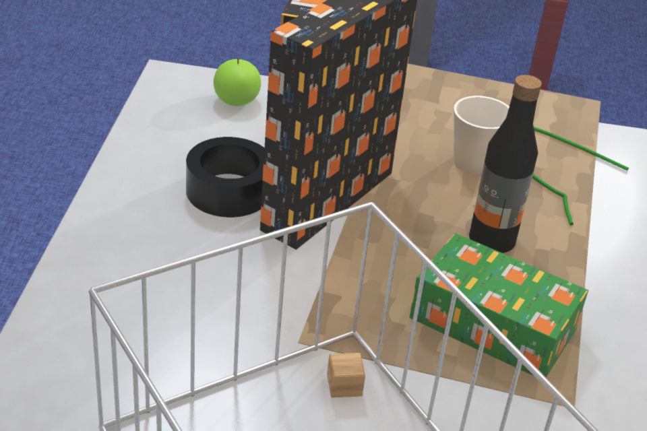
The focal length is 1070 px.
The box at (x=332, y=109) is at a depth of 122.9 cm.
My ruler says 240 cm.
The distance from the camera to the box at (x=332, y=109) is 240 cm.
